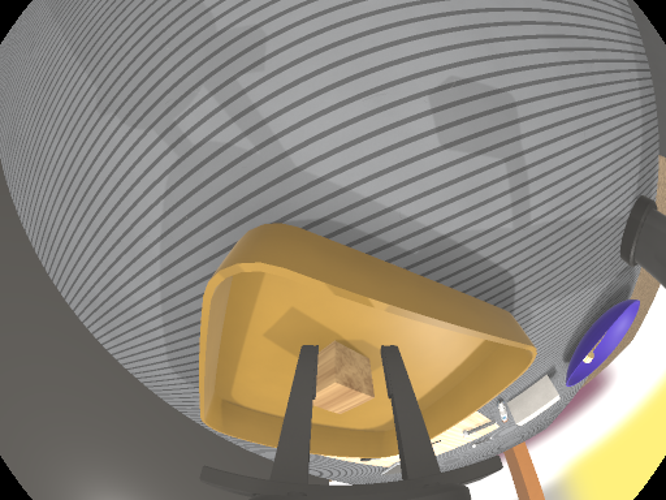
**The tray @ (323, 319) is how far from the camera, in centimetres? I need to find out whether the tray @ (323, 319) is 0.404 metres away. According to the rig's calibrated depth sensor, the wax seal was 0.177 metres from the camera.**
16.1 cm.

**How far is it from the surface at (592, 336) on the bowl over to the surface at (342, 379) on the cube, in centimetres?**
34.4 cm.

